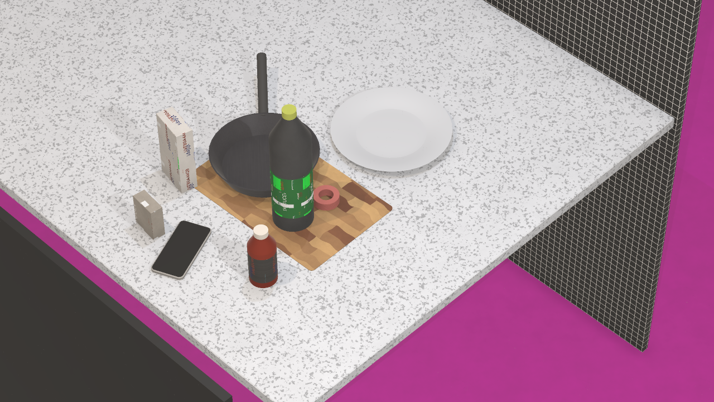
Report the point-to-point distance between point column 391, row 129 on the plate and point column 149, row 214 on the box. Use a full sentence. As the crow flies, point column 391, row 129 on the plate to point column 149, row 214 on the box is 0.6 meters.
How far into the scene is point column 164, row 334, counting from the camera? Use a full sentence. Point column 164, row 334 has a depth from the camera of 5.03 meters.
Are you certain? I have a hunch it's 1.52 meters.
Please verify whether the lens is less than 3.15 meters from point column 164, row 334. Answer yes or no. No
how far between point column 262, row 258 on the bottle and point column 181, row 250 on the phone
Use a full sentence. The distance from point column 262, row 258 on the bottle to point column 181, row 250 on the phone is 0.22 meters.
